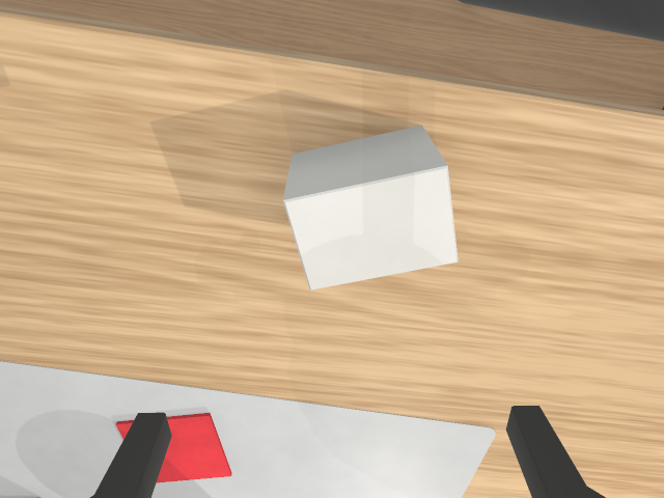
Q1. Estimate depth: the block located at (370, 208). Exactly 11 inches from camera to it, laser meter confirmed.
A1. 11 inches.

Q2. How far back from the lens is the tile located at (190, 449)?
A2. About 20 inches.

